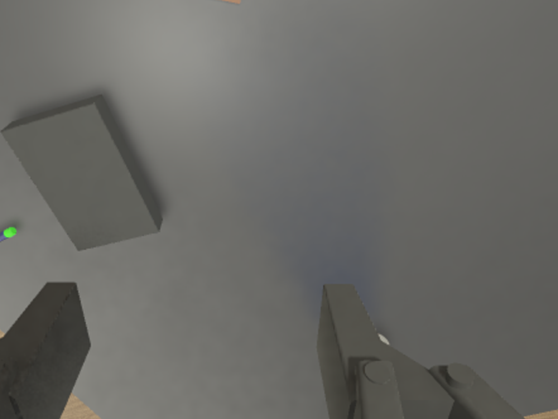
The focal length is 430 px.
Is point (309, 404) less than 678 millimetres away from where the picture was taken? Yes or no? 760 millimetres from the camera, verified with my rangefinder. no
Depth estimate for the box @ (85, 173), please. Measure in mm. 444 millimetres
